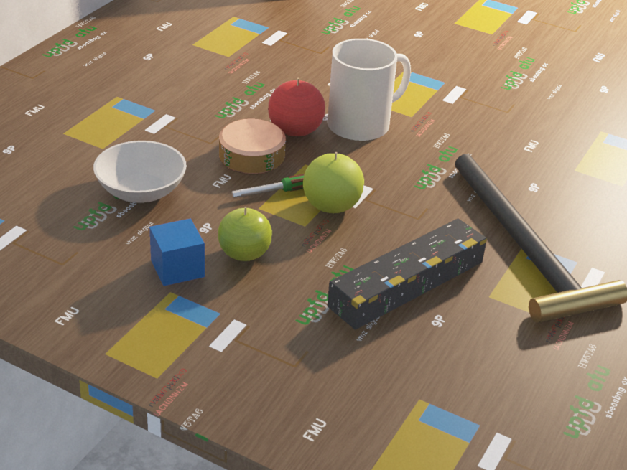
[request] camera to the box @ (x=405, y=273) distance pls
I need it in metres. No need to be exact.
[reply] 1.19 m
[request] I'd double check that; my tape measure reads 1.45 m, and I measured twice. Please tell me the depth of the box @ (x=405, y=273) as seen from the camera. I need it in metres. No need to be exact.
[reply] 1.45 m
